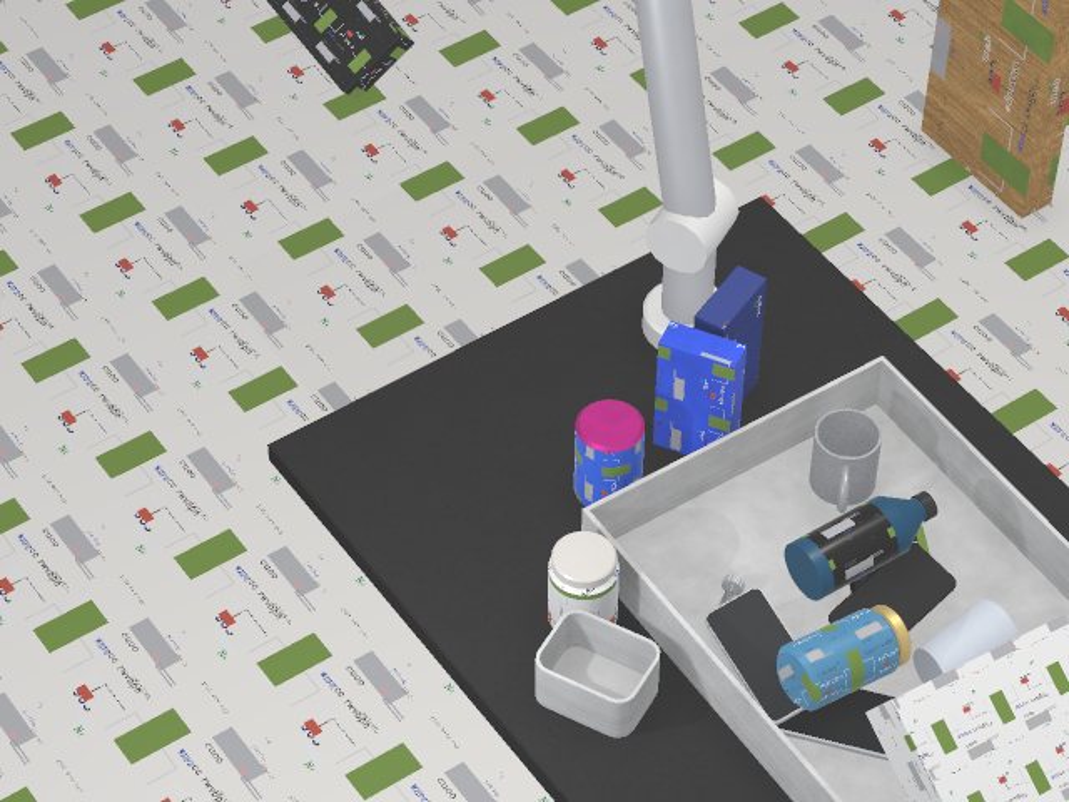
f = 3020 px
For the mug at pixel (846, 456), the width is 7 cm.
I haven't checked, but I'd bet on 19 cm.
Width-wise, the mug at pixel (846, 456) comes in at 7 cm.
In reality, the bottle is 7 cm wide.
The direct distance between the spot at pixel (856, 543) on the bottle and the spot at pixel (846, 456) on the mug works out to 22 cm.
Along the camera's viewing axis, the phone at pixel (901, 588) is 315 cm out.
